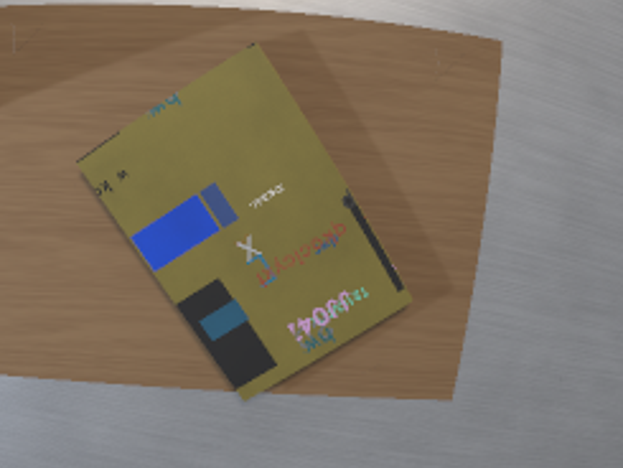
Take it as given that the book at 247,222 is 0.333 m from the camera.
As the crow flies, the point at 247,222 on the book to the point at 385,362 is 0.116 m.
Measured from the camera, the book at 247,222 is 0.333 m away.
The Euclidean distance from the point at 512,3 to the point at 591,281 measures 0.17 m.
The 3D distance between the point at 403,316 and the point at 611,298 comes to 0.14 m.
